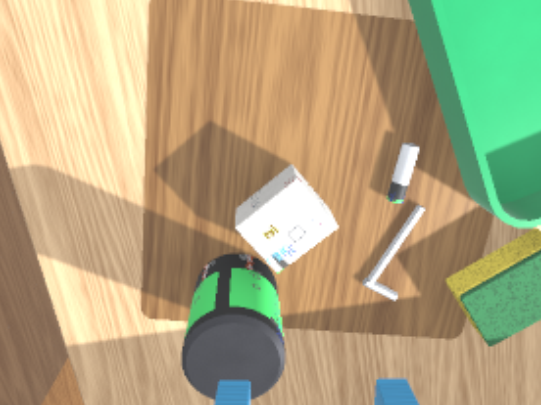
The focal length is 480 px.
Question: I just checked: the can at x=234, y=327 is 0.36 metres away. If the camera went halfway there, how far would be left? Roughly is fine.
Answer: 0.18 metres

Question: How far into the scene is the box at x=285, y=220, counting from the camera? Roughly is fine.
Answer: 0.41 metres

